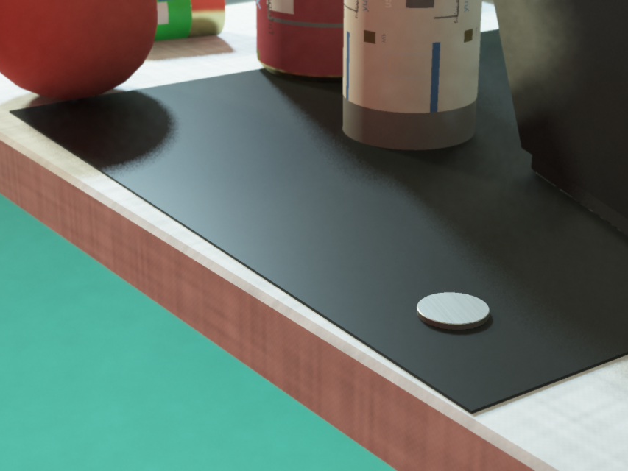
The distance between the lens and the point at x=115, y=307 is 208.8 centimetres.
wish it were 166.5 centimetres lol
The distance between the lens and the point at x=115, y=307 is 208.8 centimetres.
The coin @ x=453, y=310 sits 33.9 centimetres from the camera.
